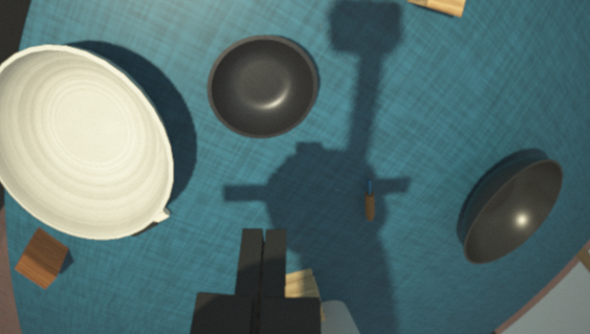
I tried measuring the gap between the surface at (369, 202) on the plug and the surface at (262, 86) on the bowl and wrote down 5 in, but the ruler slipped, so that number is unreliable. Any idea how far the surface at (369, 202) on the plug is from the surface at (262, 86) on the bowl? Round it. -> Somewhere around 6 in.
